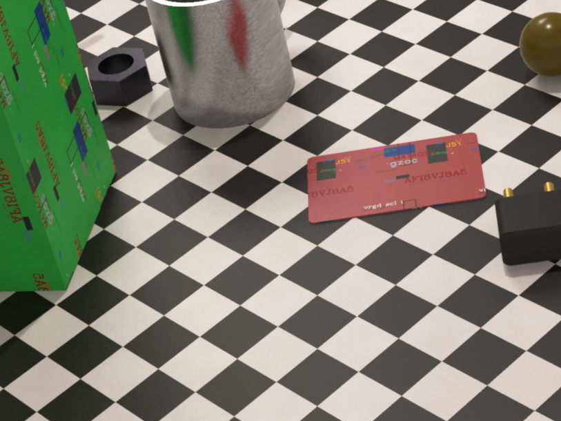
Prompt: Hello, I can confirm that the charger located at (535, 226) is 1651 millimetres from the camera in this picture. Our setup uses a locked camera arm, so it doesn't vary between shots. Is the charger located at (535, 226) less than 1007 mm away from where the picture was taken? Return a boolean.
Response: false

